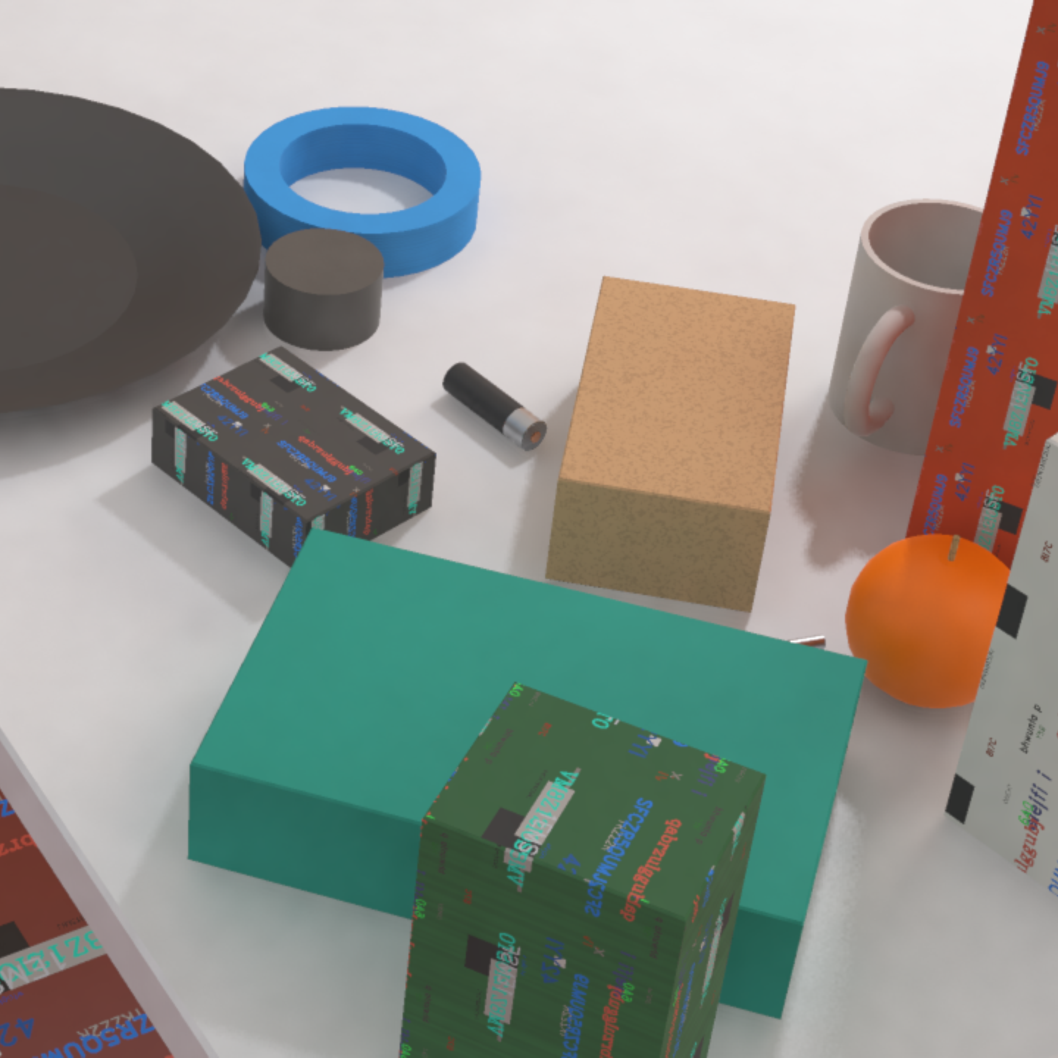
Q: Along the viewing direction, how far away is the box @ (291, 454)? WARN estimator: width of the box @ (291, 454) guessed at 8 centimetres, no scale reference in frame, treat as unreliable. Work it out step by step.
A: True size ≈ 9.8 cm
Endpoints: (199, 386), (388, 530)
Size in pixels = √((388 − 199)² + (530 − 386)²) = 238 px
Focal length ≈ 2710 px
Distance from the camera = focal length × true size ÷ size in pixels = 2710 × 9.8 ÷ 238 = 111.6 cm
